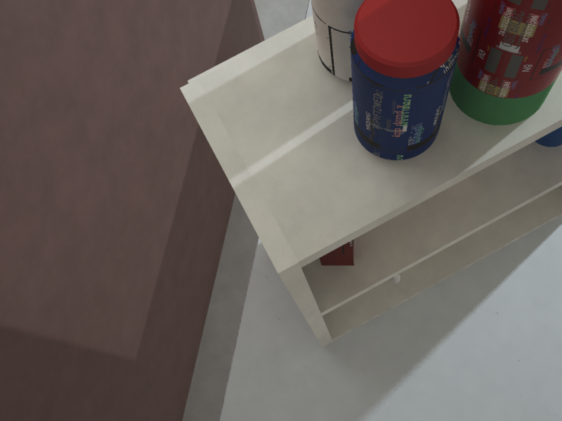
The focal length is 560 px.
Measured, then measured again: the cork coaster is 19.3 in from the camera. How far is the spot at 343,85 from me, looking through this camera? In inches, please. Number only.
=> 18.6
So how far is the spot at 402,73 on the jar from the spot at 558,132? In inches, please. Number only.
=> 14.5
